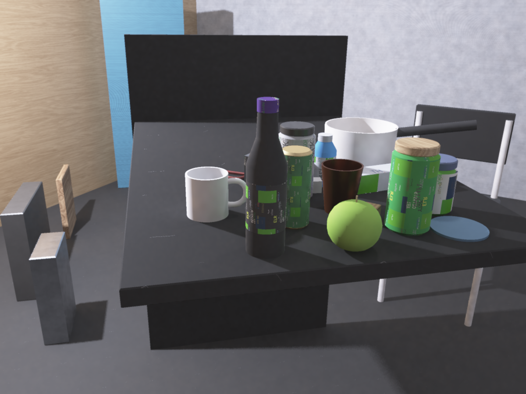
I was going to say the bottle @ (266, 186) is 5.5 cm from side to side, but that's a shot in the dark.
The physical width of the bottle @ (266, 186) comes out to 5.8 cm.
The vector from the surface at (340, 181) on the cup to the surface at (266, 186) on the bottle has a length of 20.7 cm.
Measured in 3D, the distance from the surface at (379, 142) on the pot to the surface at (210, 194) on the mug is 44.9 cm.
